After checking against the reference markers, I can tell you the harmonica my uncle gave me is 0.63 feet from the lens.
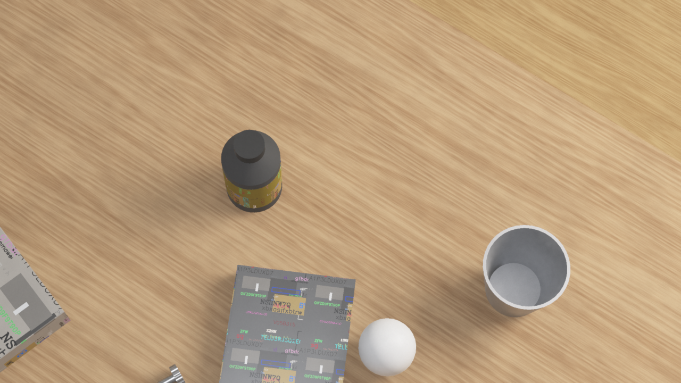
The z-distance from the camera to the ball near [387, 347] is 4 feet.
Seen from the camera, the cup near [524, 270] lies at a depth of 4 feet.
